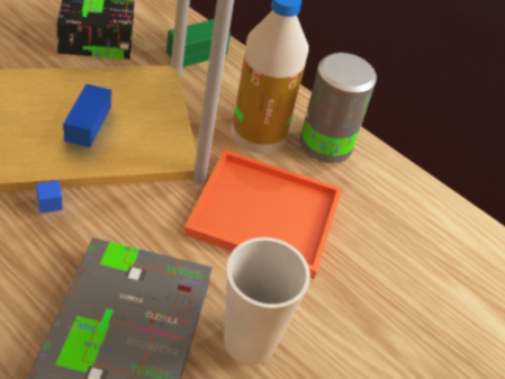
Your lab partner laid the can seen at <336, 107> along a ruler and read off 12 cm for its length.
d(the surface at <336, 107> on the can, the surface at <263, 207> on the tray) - 12.4 cm
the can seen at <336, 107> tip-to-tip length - 12 cm
